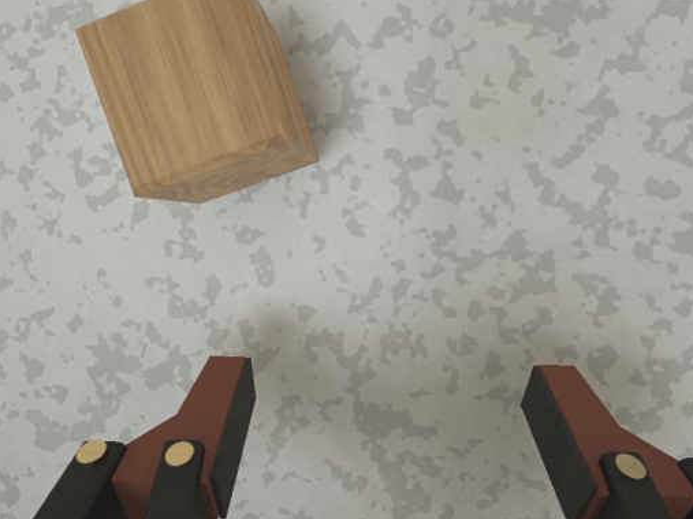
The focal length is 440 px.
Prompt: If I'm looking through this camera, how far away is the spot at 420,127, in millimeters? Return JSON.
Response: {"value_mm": 116}

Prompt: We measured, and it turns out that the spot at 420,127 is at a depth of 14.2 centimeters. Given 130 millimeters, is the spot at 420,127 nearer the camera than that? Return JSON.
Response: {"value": false}

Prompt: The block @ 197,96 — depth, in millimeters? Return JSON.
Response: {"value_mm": 104}

